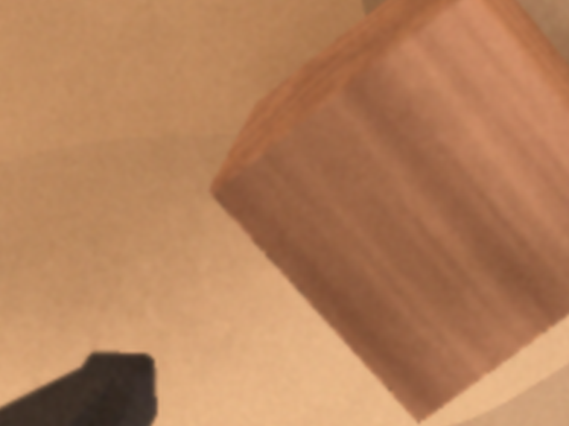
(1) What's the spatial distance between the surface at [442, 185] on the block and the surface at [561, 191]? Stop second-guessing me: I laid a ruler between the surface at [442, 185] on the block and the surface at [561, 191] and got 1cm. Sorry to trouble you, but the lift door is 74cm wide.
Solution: 1cm.
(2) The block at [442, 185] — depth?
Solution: Around 10.8cm.
